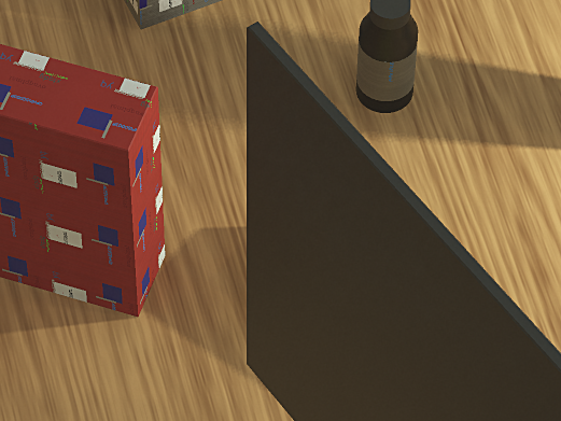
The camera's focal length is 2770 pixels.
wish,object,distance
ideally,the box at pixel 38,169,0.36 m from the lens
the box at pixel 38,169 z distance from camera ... 1.89 m.
